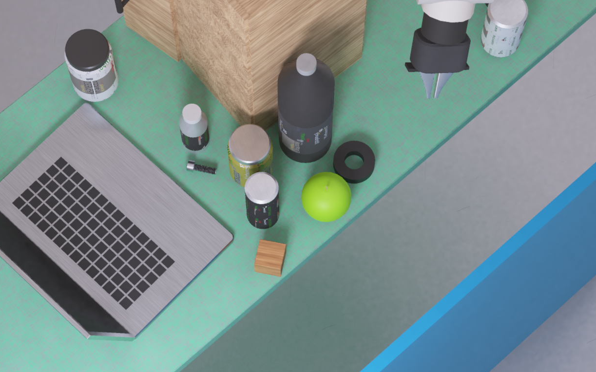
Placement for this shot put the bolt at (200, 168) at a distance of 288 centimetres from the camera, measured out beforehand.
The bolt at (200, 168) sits 288 centimetres from the camera.
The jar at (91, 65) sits 281 centimetres from the camera.
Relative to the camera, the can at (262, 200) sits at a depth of 273 centimetres.
